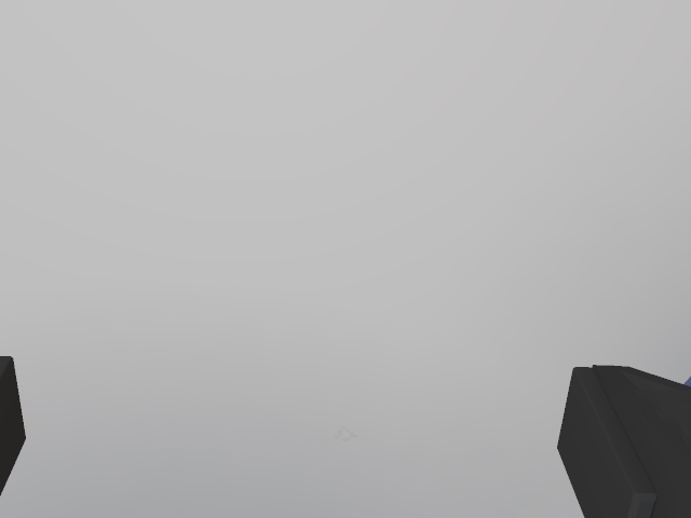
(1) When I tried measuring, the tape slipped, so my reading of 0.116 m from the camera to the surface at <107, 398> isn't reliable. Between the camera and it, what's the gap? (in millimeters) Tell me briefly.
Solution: 151mm or so.
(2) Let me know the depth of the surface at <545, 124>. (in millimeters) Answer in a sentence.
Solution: The surface at <545, 124> sits about 130mm away.
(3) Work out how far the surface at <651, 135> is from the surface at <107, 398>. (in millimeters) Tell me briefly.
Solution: Somewhere around 100mm.
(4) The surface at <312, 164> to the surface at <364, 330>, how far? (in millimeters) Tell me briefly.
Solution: Just about 31mm.
